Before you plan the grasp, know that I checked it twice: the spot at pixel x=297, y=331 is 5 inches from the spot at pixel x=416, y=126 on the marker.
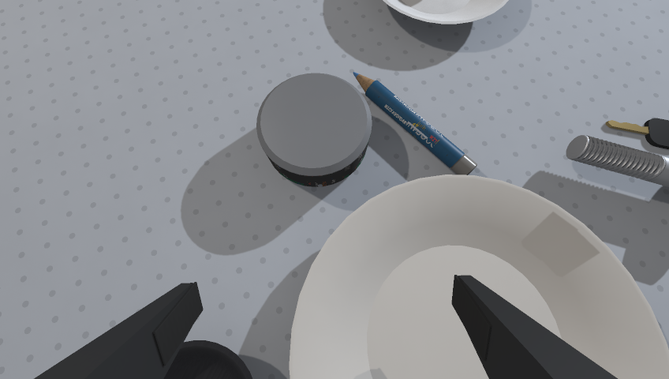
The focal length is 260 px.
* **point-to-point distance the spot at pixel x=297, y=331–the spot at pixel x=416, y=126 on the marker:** 5 inches
